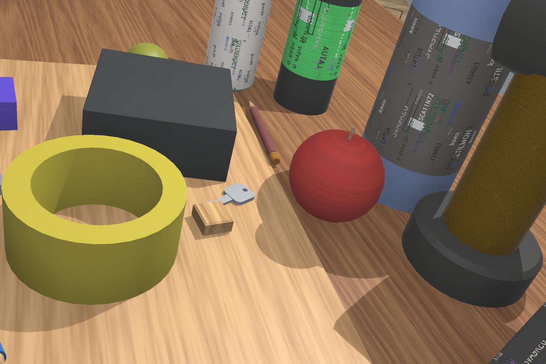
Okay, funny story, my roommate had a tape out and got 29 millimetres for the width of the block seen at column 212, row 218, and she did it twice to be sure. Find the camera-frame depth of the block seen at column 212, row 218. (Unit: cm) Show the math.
True span ≈ 2.9 cm, as given
Edge pixels: (194, 220), (229, 215)
Apparent span = √((229 − 194)² + (220 − 215)²) = 35 px
Focal length ≈ 570 px
Depth = focal length × true span ÷ apparent span = 570 × 2.9 ÷ 35 = 47.2 cm
